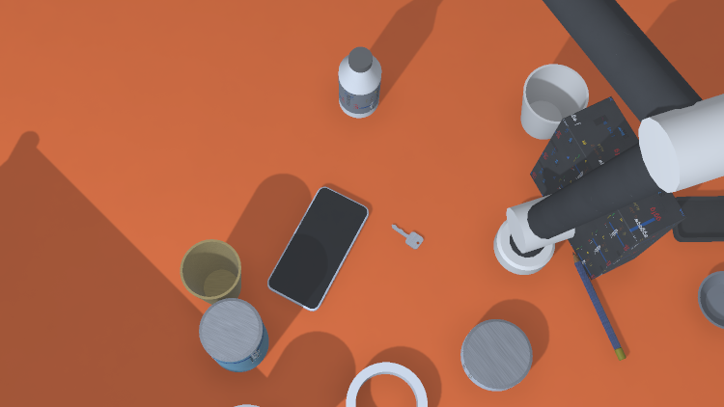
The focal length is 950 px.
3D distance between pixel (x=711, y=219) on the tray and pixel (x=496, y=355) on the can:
35 cm
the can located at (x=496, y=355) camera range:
115.9 cm
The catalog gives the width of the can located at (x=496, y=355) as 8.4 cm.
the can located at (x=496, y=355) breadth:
8.4 cm
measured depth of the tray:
124.2 cm
